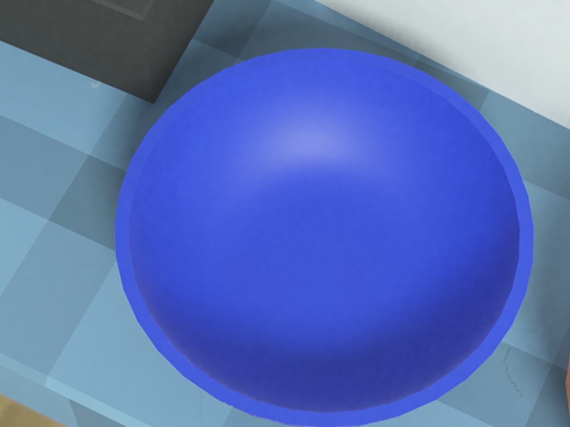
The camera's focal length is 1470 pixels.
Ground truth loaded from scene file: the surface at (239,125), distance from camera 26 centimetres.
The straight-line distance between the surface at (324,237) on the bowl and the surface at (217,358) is 3 centimetres.
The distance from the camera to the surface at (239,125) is 26 centimetres.
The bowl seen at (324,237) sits 26 centimetres from the camera.
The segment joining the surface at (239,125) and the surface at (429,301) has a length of 5 centimetres.
